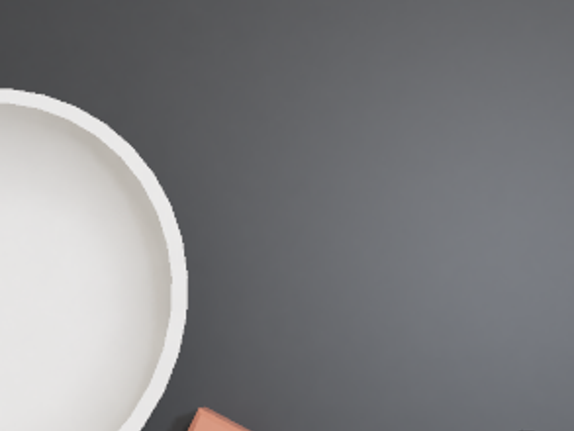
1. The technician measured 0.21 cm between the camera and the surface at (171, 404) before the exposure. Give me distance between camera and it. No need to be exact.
That 0.21 cm doesn't fit this picture. I'd estimate 0.21 m.
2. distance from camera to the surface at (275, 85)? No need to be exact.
0.22 m
